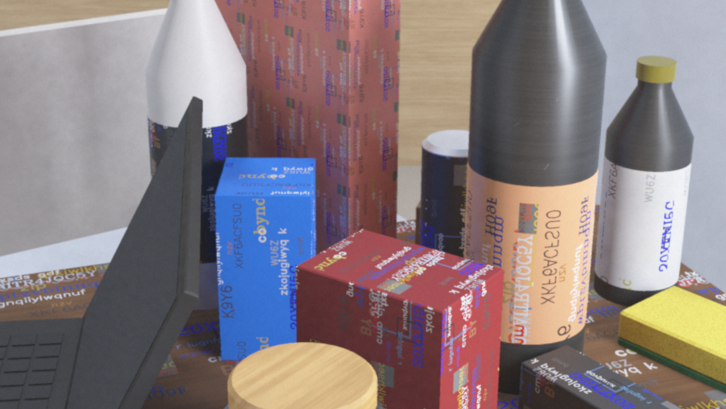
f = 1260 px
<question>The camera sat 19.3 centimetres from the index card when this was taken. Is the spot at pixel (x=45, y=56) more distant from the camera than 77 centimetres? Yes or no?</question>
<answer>yes</answer>
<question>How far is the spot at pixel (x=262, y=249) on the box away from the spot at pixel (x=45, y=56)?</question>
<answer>roughly 42.2 centimetres</answer>
